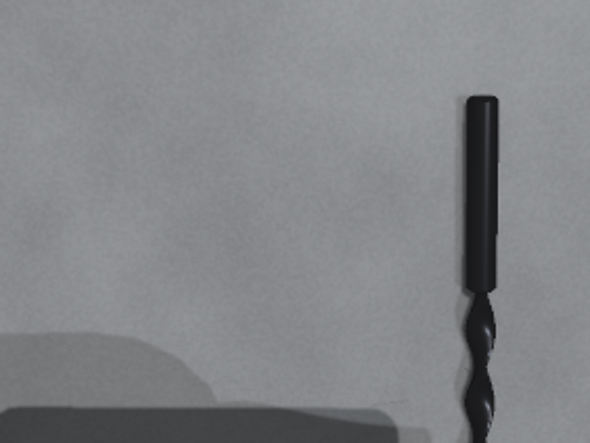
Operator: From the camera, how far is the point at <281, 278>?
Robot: 18.4 cm
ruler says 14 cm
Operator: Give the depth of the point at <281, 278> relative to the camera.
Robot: 14 cm
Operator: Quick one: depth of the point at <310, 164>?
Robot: 13.6 cm
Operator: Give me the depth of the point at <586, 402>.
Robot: 14.2 cm
